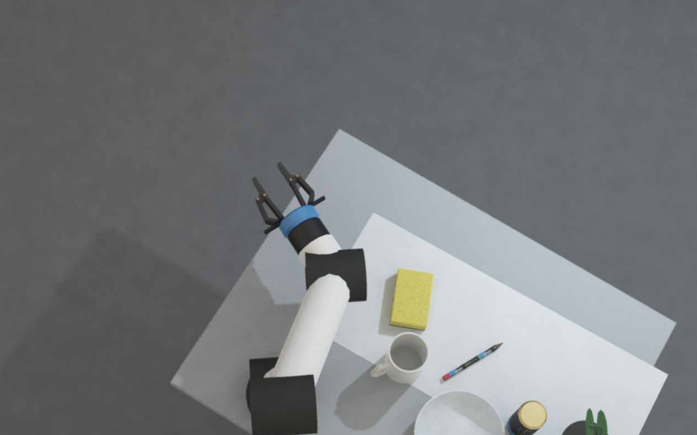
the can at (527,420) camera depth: 2.28 meters
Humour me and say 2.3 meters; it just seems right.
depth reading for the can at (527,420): 2.28 meters
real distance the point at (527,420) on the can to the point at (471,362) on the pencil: 0.2 meters
